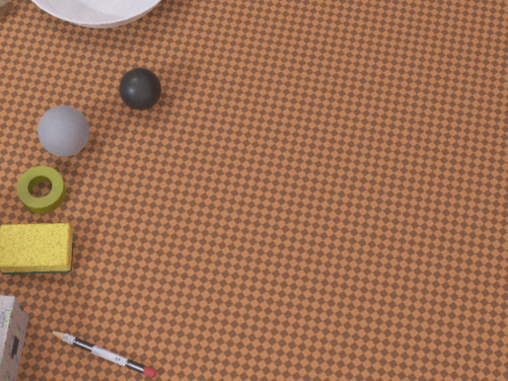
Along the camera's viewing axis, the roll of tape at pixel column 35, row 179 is 1.36 m out.
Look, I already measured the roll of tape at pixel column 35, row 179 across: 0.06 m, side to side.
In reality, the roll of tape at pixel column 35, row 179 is 0.06 m wide.
